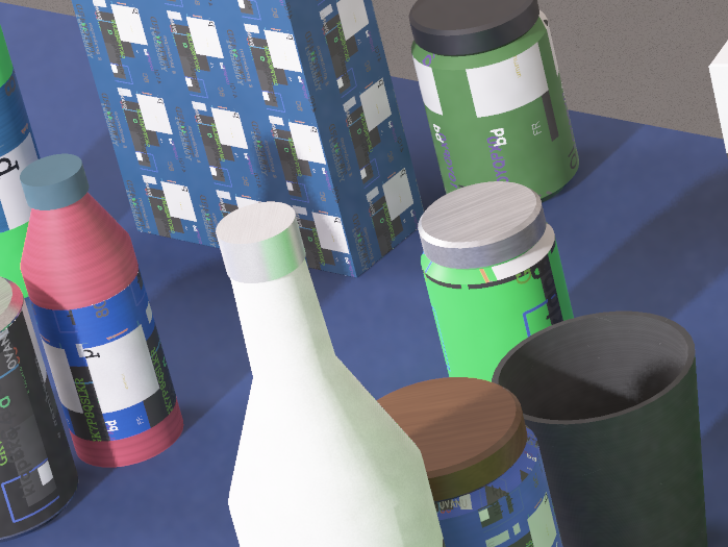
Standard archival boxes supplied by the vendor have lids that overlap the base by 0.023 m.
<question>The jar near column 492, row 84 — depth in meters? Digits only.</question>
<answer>2.1</answer>
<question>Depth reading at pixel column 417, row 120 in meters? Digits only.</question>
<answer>2.25</answer>
